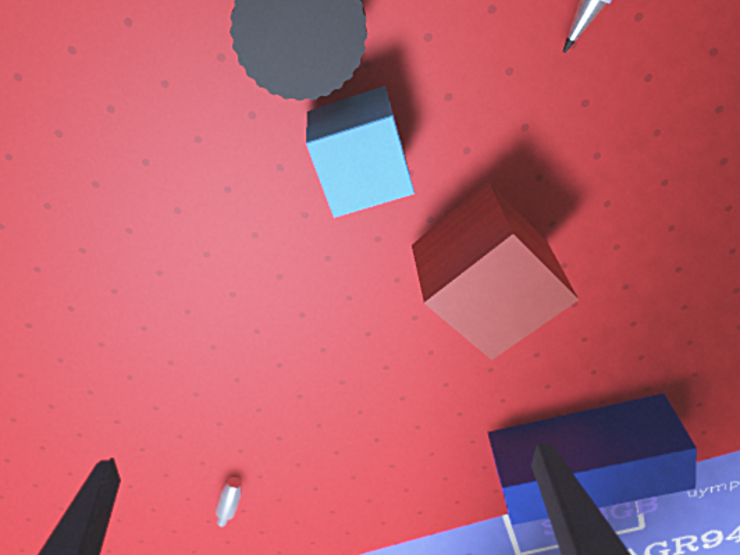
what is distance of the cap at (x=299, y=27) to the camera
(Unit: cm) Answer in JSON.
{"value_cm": 19.8}

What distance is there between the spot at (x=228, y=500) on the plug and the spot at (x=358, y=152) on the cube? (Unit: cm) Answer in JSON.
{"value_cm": 21.1}

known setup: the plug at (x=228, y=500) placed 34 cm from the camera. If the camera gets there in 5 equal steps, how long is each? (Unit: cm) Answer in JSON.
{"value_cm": 6.8}

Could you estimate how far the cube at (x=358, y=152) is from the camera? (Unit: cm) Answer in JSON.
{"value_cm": 21.6}

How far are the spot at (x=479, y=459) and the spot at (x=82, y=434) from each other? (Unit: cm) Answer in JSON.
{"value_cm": 20.4}

